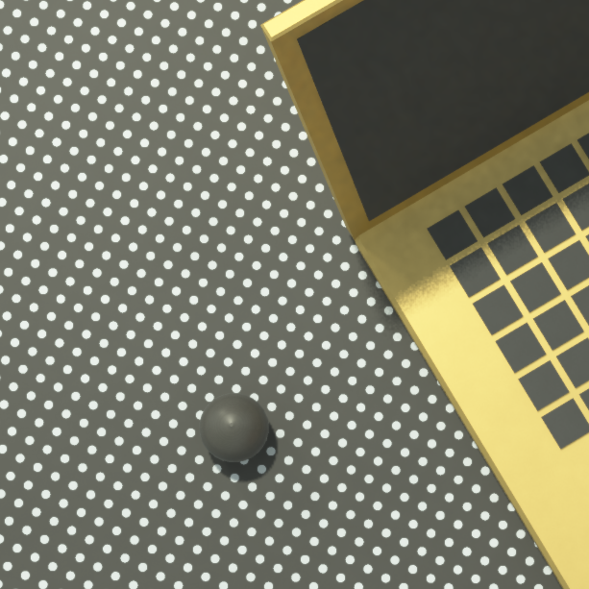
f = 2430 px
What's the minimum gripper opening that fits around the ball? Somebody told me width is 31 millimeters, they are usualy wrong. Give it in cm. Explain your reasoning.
Distance: about 102.4 cm
Edge pixels: (209, 451), (257, 403)
Span in the image = sqrt((257 - 209)^2 + (451 - 403)^2) = 68 px
Actual span = distance * span in the image / focal length = 102.4 * 68 / 2430 = 2.9 cm
